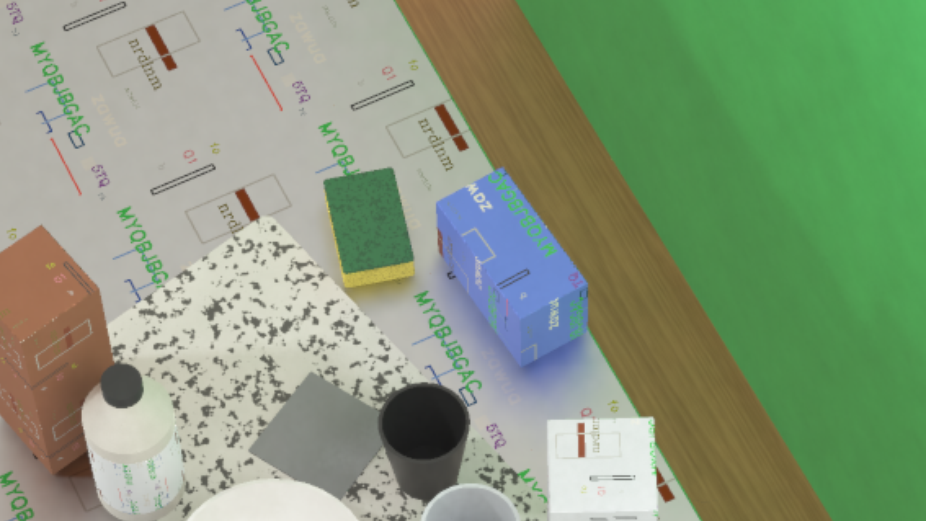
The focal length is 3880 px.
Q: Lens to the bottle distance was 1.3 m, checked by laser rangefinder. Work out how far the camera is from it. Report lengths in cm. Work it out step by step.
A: Depth = 130.0 cm (given)
Answer: 130.0 cm
